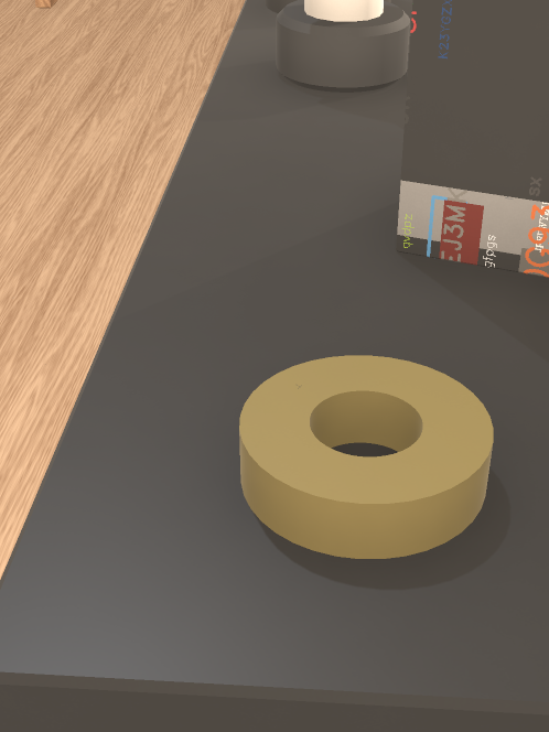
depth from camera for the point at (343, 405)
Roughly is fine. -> 31 centimetres
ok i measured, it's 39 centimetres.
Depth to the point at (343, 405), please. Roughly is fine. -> 39 centimetres
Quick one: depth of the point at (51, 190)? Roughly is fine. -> 290 centimetres
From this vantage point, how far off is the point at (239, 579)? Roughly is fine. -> 34 centimetres
